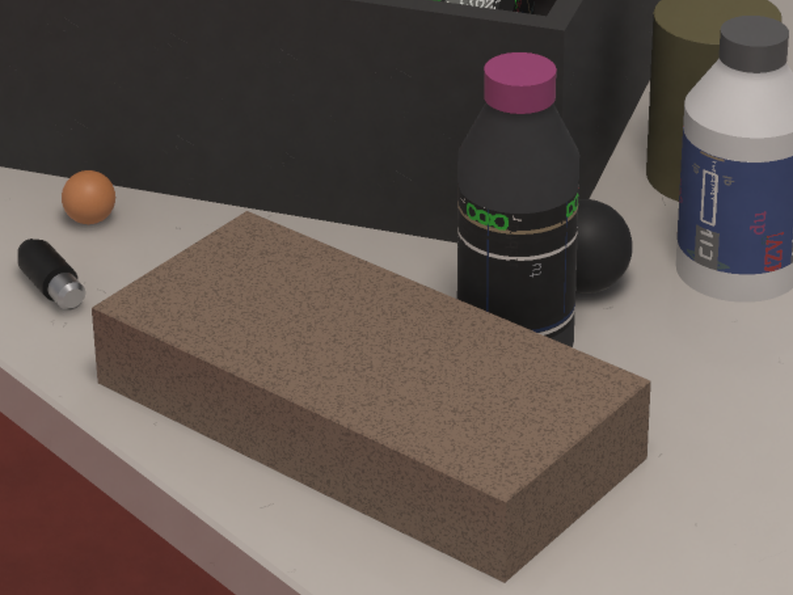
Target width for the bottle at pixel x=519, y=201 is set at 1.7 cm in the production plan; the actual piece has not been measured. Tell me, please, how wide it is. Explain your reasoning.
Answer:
Depth ≈ 104.5 cm
Edge pixels: (458, 199), (577, 199)
Span in the image = 577 - 458 = 119 px
Focal length ≈ 2470 px
Physical span = depth · span in the image / focal length = 104.5 · 119 / 2470 = 5.0 cm
